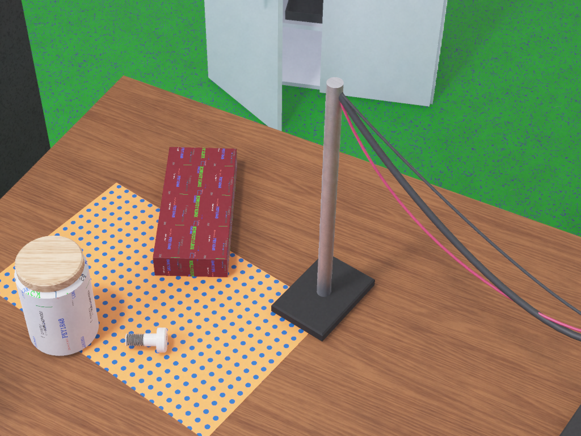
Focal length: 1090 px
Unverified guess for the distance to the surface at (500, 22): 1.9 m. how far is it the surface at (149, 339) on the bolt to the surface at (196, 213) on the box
0.21 m
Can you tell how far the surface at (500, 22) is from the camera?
3.07 m
